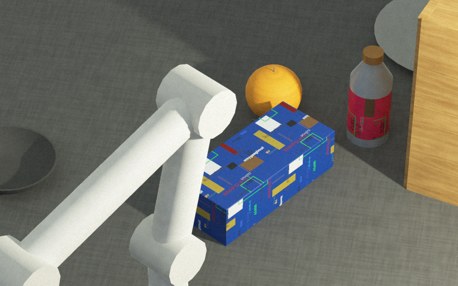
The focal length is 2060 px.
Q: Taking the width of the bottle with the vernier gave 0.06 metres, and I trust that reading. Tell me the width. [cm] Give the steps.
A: Real span ≈ 6.0 cm, as given
Answer: 6.0 cm
